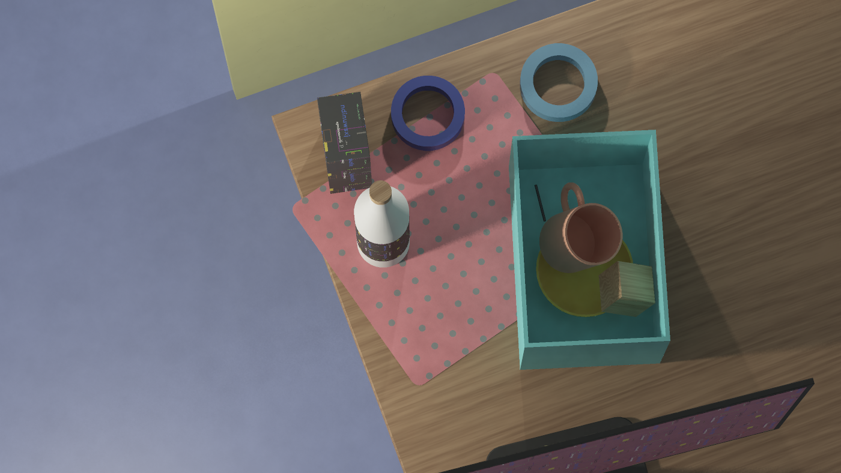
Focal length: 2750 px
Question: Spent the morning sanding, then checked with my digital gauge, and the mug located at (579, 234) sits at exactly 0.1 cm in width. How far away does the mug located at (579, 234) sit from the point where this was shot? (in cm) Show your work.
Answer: 0.1 cm can't be right, so I'll go by the picture.
Physical span ≈ 10.7 cm
Endpoints: (549, 218), (617, 253)
Span in the image = √((617 - 549)² + (253 - 218)²) = 76 px
Distance = focal length · physical span / span in the image = 2750 · 10.7 / 76 = 387.2 cm
